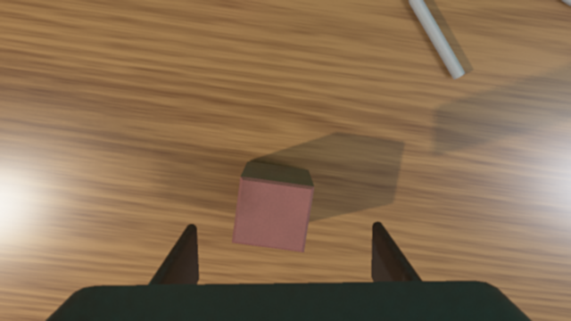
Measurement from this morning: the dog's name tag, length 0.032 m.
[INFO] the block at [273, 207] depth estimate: 0.213 m
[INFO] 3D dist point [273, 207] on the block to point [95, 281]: 0.13 m
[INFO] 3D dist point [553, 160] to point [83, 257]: 0.279 m
